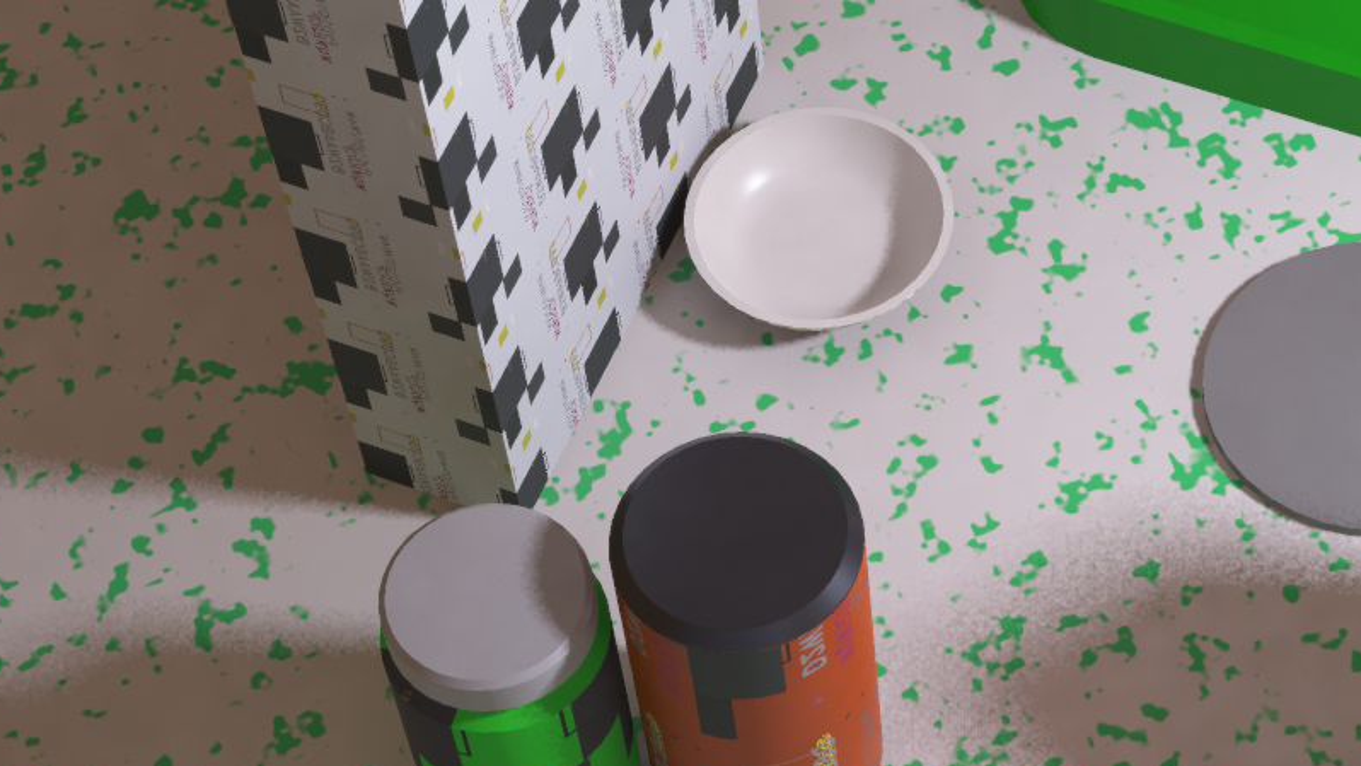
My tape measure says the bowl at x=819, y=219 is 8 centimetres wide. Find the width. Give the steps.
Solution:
True size ≈ 8.0 cm (as stated)
There's nothing to calculate: the width is 8.0 cm.
